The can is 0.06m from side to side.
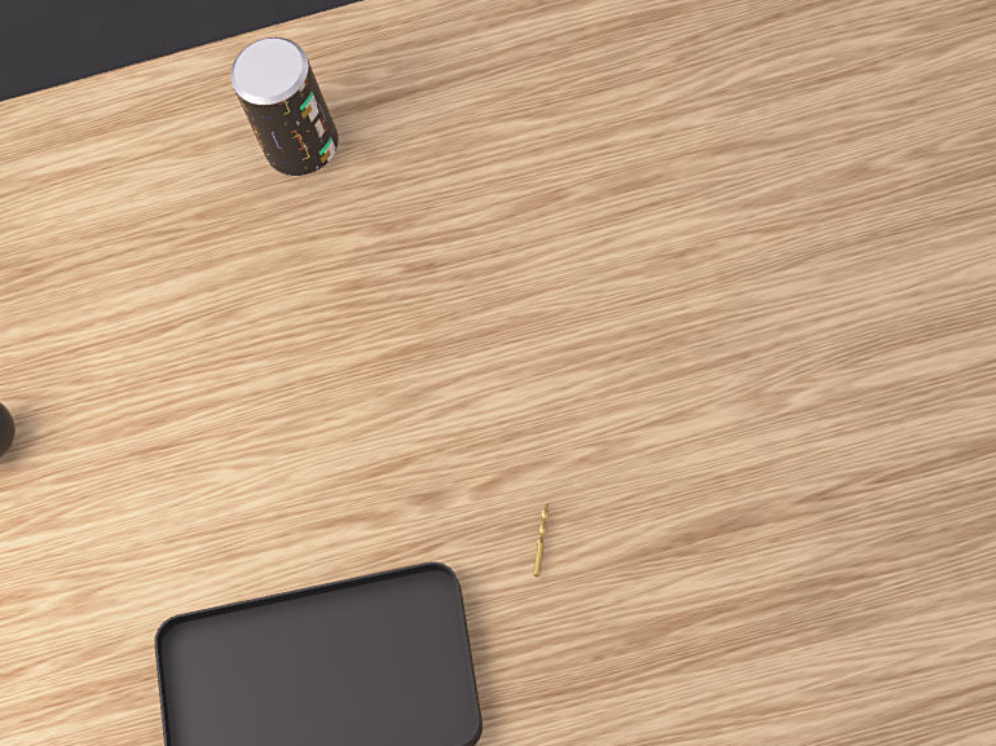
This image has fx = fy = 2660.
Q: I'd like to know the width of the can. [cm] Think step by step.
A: Actual span = 6.0 cm (given)
Answer: 6.0 cm
